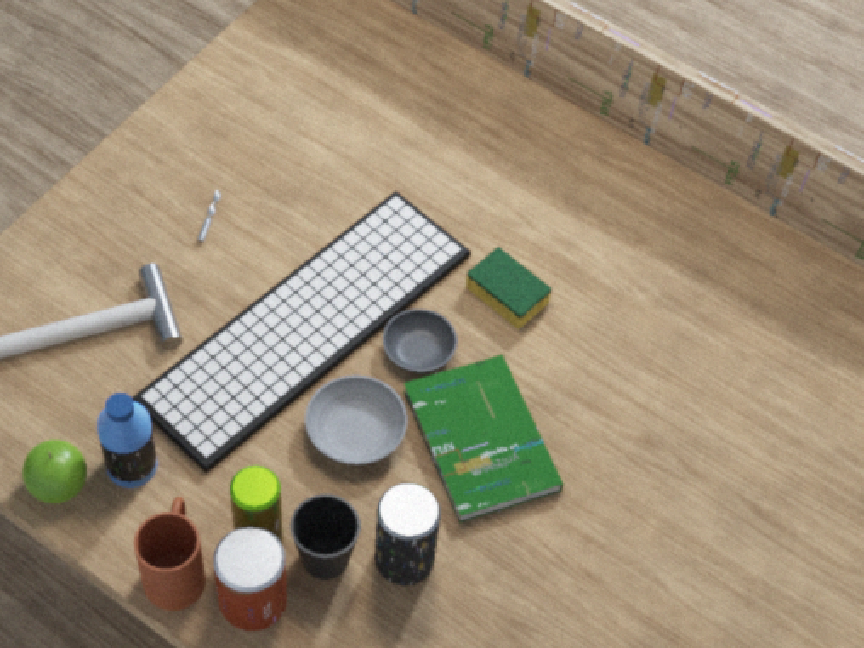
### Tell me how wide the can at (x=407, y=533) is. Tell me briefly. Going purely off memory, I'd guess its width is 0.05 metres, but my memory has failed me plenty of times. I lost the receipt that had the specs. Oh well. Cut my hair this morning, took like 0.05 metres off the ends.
0.07 metres, roughly.

